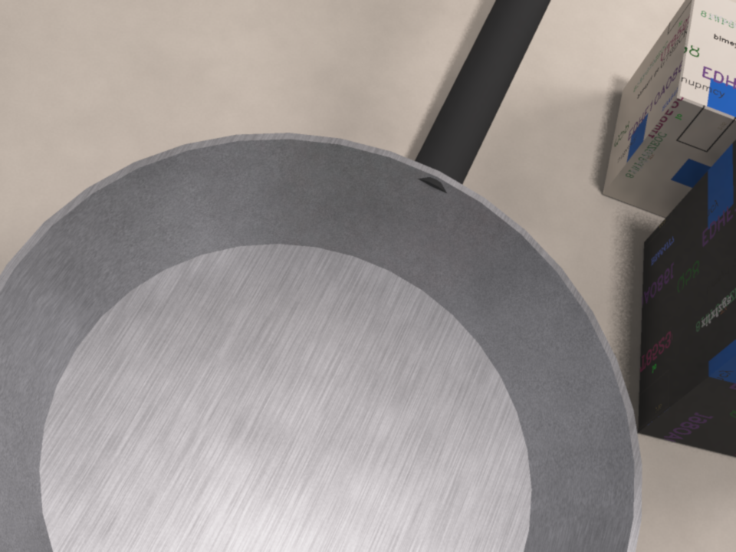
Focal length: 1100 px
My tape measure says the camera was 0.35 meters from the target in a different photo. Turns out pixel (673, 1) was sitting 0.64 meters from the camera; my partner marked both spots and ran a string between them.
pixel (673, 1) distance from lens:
0.64 meters.
